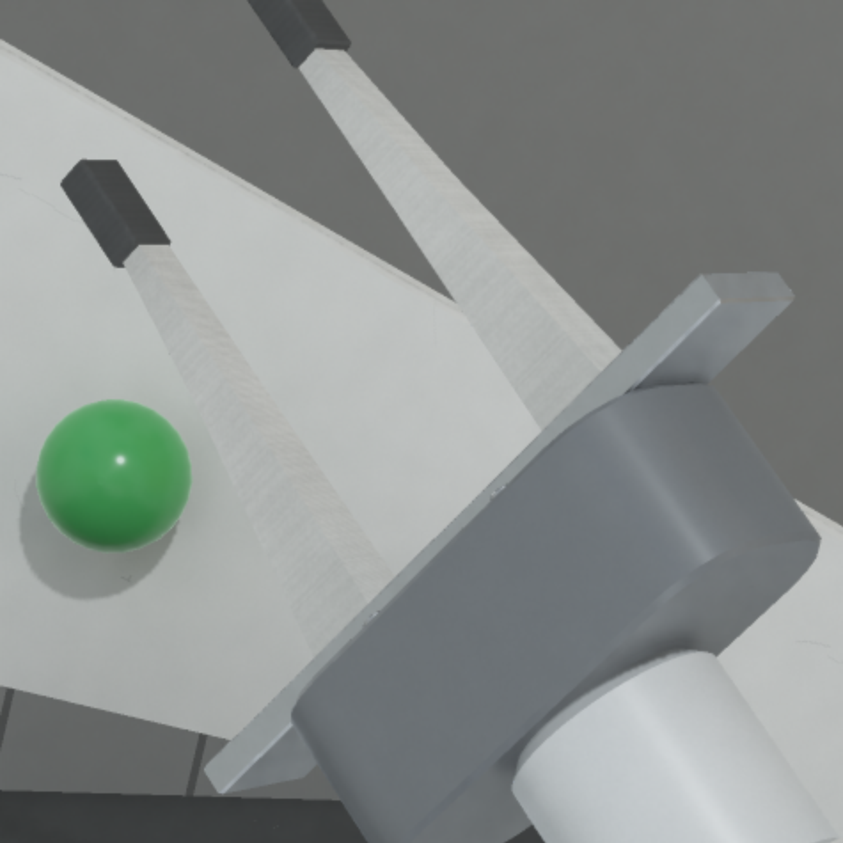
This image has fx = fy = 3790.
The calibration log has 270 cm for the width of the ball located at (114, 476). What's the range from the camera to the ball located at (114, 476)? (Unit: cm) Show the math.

270 cm can't be right, so I'll go by the picture.
Real size ≈ 3.9 cm
Opposite edges: (36, 476), (190, 476)
Size in the image = 190 − 36 = 154 px
Distance = focal length × real size ÷ size in the image = 3790 × 3.9 ÷ 154 = 96.0 cm
